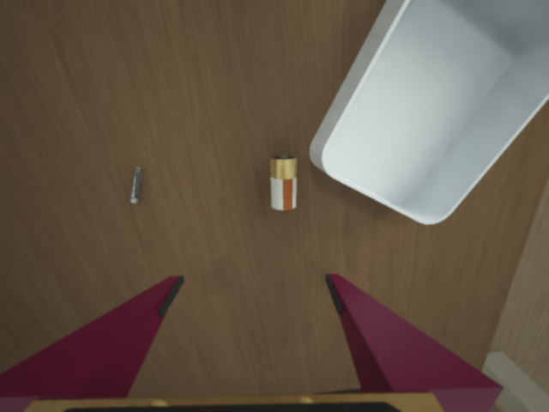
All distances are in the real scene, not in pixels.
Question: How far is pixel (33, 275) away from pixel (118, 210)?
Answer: About 154 millimetres.

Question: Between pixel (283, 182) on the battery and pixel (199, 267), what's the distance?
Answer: About 156 millimetres.

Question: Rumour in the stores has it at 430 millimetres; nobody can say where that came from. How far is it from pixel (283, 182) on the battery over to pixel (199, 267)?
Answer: About 156 millimetres.

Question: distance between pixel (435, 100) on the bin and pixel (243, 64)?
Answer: About 183 millimetres.

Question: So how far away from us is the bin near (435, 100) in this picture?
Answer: About 187 millimetres.

